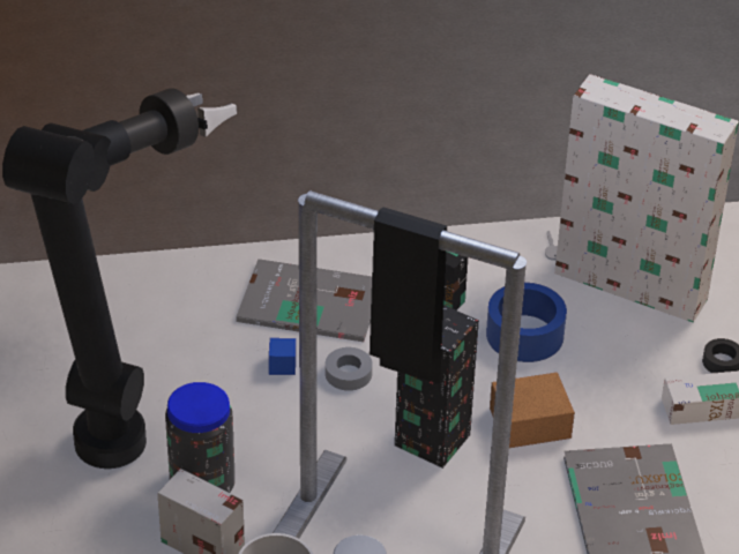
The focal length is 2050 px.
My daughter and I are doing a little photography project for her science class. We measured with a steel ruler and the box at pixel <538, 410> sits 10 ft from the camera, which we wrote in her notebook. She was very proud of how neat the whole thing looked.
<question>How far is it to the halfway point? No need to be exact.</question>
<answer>5 ft</answer>
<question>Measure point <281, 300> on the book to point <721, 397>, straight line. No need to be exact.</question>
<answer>2 ft</answer>
